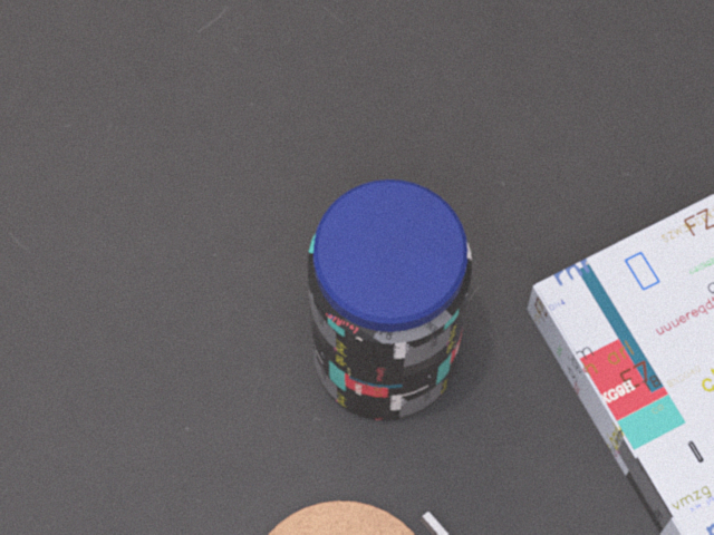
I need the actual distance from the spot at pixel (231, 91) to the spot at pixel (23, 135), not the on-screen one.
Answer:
110mm
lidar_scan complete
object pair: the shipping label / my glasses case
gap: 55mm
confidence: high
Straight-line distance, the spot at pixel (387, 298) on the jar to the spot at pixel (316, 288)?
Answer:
37mm
